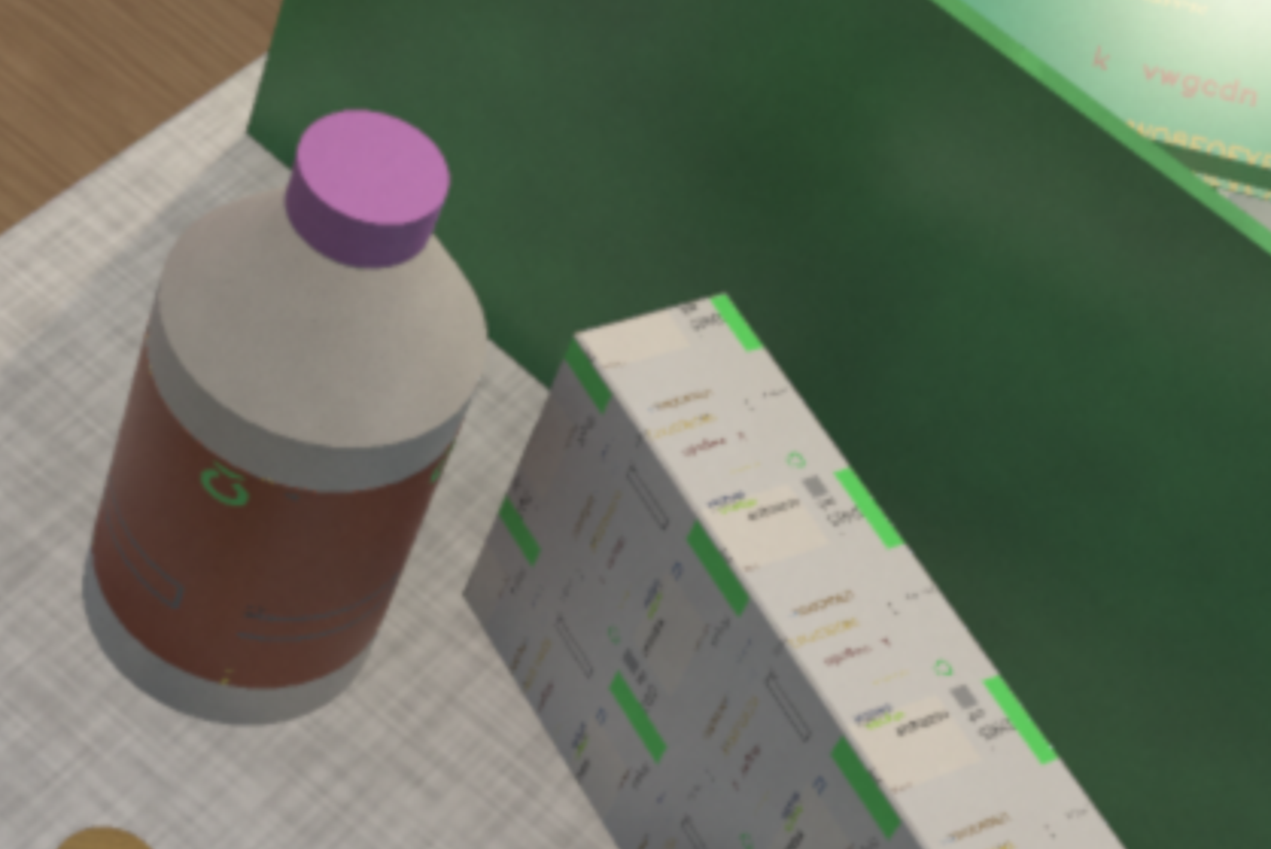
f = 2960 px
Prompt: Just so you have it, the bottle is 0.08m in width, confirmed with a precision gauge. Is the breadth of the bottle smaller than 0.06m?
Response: nope

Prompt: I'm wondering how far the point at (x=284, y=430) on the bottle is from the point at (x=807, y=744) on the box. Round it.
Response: ~0.15m

